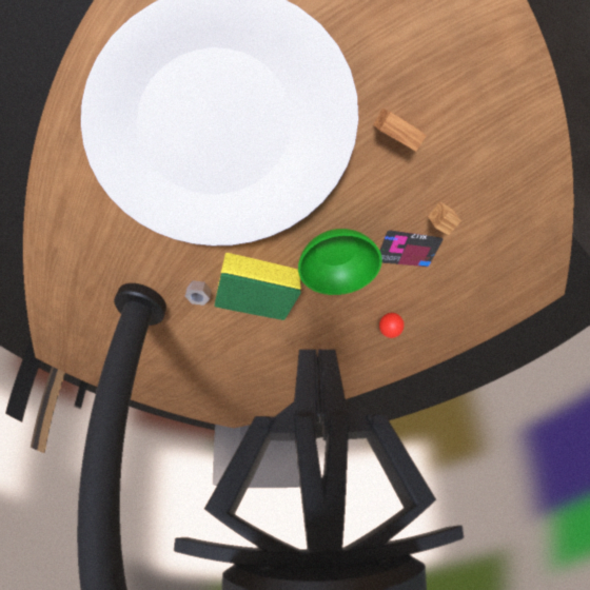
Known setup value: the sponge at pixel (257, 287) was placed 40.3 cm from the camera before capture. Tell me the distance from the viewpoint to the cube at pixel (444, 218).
The camera is 33.3 cm from the cube at pixel (444, 218).
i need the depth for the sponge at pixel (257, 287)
No need to estimate: it's 40.3 cm.
